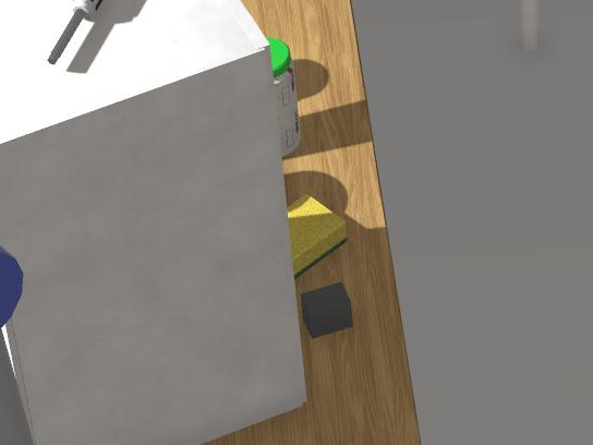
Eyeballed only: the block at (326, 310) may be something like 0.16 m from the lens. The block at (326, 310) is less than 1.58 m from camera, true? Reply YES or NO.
NO
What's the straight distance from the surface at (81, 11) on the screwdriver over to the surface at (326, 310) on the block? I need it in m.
Around 0.54 m.
